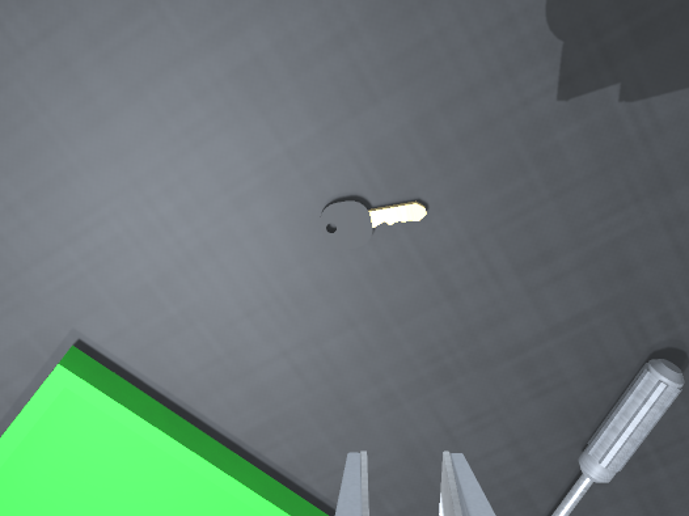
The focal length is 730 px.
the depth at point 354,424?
approximately 312 mm
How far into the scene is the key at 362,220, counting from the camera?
approximately 272 mm
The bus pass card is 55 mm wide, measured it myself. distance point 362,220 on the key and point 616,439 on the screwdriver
approximately 135 mm
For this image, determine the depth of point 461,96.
approximately 256 mm
